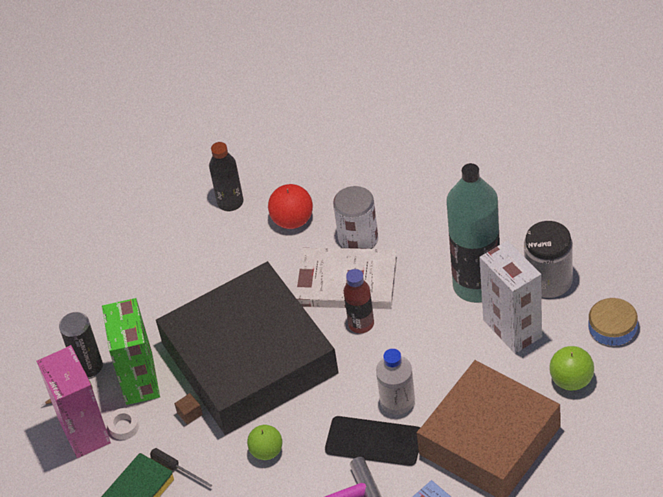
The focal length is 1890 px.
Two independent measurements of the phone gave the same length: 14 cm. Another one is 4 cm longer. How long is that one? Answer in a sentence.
Going by the figure you gave, it's 18 cm.
